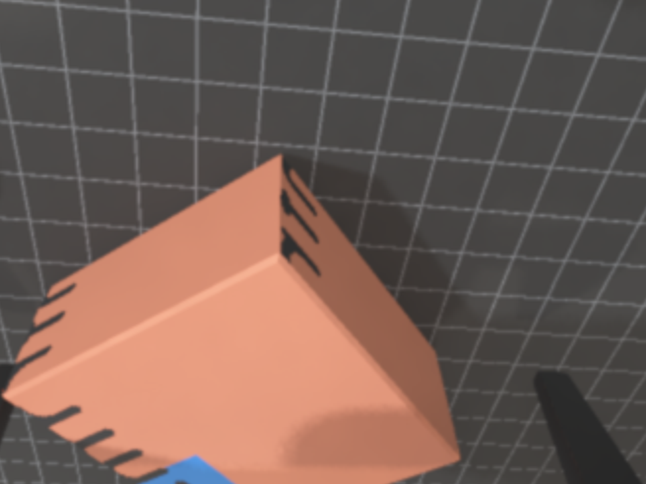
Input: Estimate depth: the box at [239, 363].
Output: 10.3 cm
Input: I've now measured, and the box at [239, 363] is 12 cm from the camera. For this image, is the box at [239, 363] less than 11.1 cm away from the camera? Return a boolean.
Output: false
